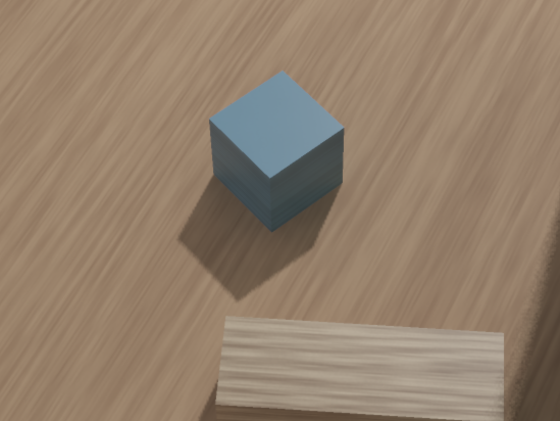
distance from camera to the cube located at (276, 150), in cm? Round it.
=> About 47 centimeters from the camera.
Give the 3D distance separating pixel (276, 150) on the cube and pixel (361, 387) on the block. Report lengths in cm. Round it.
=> I get 8 centimeters.
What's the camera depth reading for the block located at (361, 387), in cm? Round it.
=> Close to 43 centimeters.
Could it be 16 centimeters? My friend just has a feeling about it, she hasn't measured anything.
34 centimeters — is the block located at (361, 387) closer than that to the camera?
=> no
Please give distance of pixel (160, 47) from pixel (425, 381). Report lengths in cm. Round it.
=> Around 16 centimeters.
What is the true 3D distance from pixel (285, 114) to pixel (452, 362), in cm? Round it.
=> 9 centimeters
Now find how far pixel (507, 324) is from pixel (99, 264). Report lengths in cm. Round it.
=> Roughly 12 centimeters.
